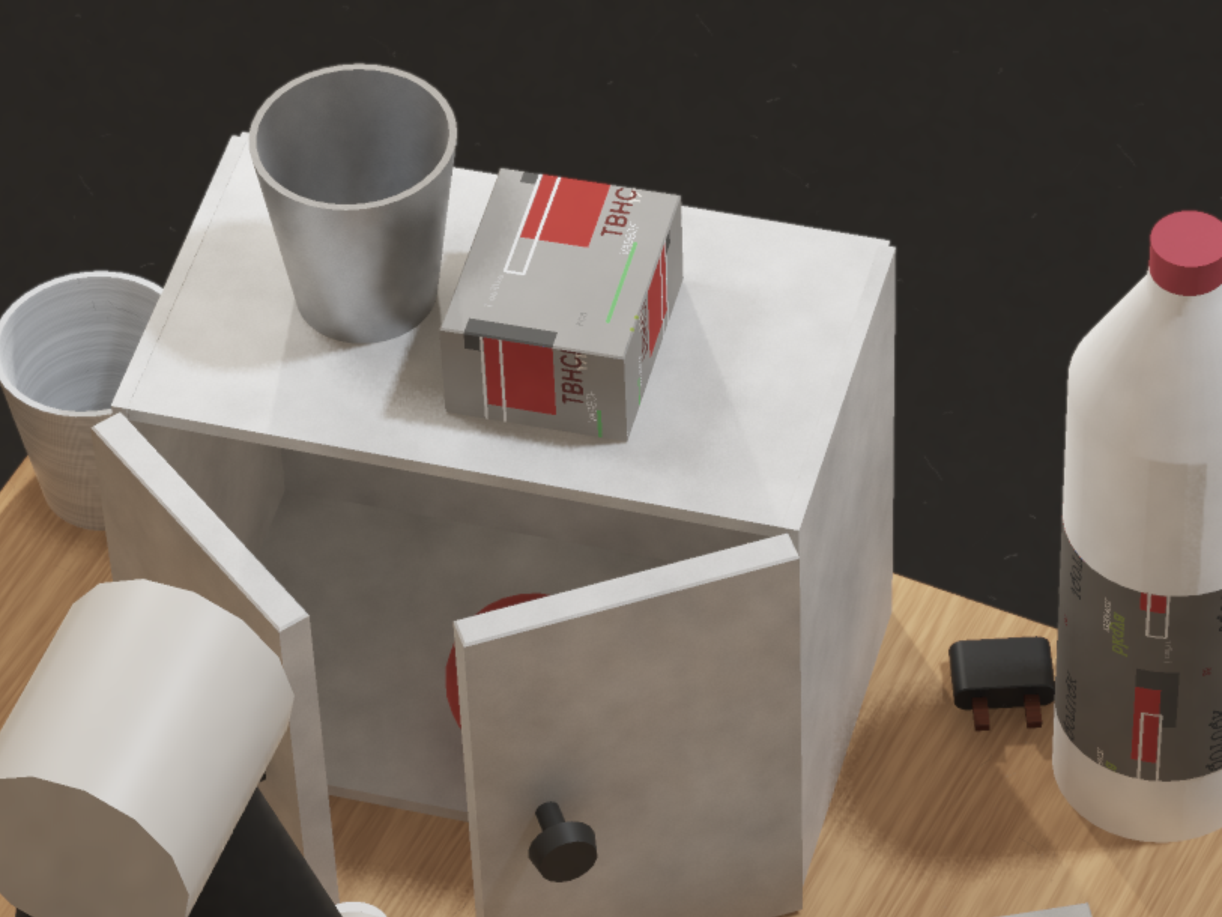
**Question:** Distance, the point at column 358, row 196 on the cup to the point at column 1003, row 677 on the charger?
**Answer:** 0.36 metres.

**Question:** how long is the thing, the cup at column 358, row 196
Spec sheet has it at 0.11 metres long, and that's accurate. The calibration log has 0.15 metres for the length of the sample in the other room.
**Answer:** 0.11 metres.

